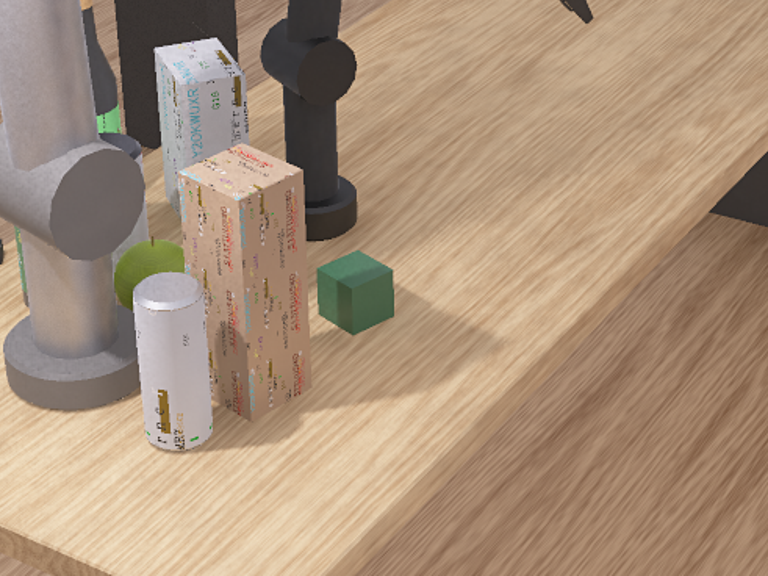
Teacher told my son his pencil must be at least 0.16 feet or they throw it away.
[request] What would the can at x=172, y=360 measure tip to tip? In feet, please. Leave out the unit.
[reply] 0.5
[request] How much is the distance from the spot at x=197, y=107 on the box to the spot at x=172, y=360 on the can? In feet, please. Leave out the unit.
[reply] 1.1
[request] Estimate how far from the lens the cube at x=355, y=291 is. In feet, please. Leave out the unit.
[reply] 5.1
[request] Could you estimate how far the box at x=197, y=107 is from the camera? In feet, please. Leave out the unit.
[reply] 5.5
